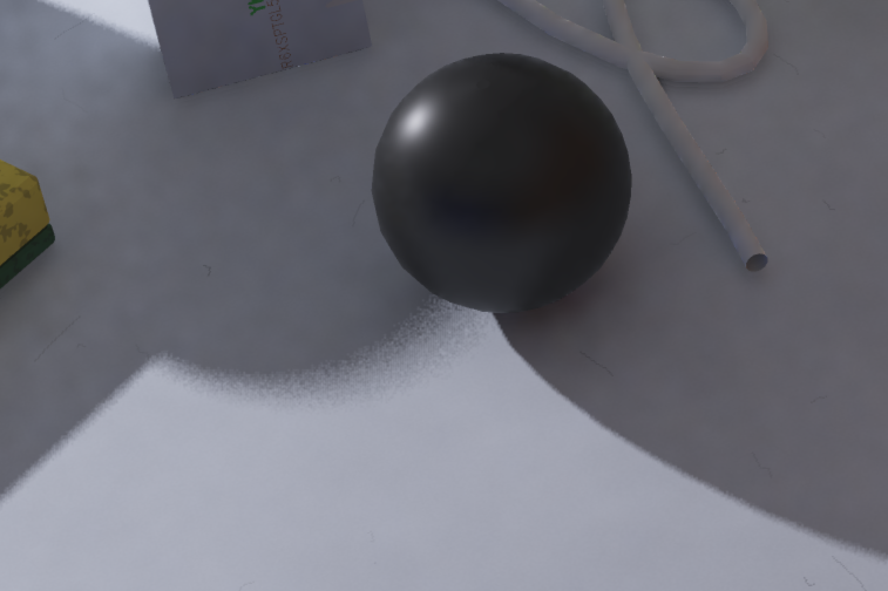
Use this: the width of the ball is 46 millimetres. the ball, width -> 46 millimetres
